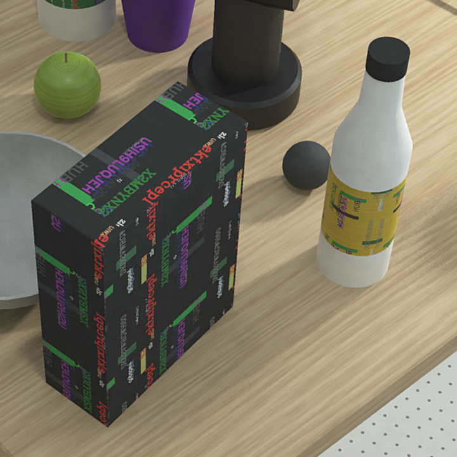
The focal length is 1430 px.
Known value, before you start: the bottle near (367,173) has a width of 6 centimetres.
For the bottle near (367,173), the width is 6 centimetres.
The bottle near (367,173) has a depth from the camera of 110 centimetres.
